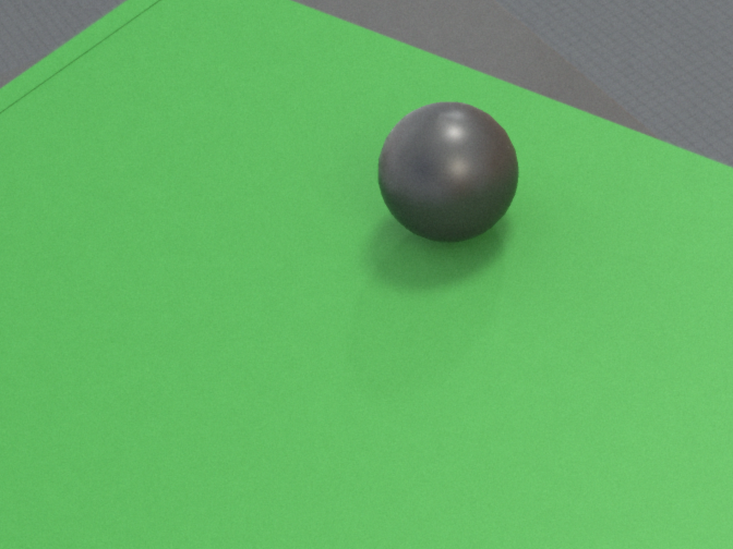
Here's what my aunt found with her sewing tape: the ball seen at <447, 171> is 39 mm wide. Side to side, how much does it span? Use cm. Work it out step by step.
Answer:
Actual size = 3.9 cm (as stated)
So the width is 3.9 cm.
